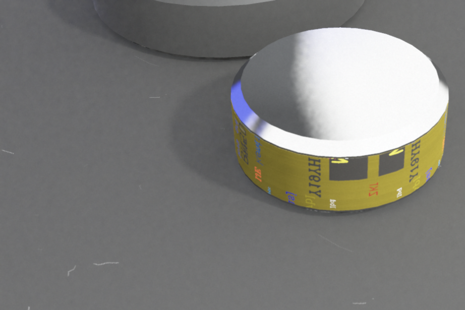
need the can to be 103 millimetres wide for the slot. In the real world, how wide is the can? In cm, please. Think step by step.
Depth ~ 34.8 cm
Edge pixels: (233, 120), (446, 120)
Size in the image = 446 - 233 = 213 px
Focal length ~ 920 px
Actual size = depth * size in the image / focal length = 34.8 * 213 / 920 = 8.1 cm
